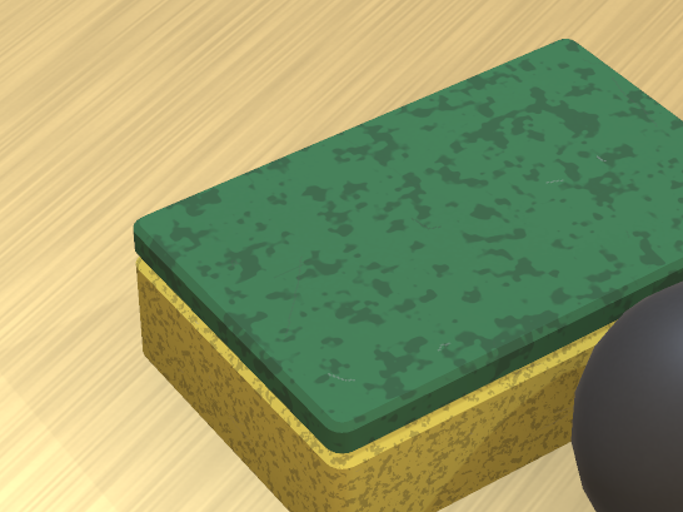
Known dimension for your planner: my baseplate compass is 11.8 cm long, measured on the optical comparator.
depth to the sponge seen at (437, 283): 33 cm
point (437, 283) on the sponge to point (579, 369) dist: 2.5 cm
